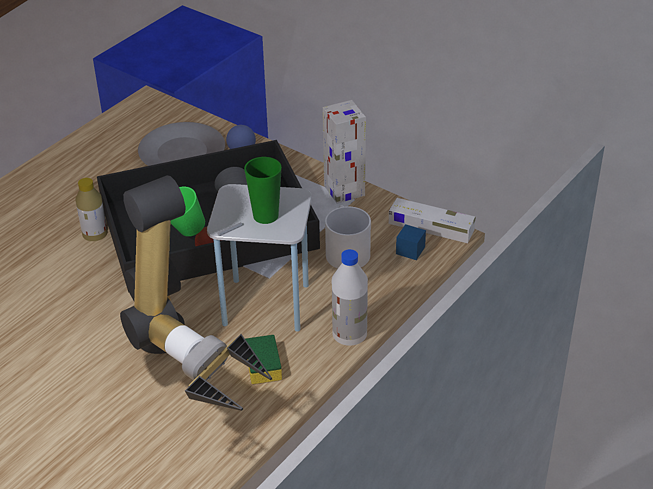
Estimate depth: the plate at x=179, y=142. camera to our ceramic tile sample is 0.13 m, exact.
about 2.67 m

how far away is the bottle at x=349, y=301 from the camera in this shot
about 2.1 m

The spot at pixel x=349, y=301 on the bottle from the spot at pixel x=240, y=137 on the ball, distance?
about 0.65 m

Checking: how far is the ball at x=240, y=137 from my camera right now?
about 2.6 m

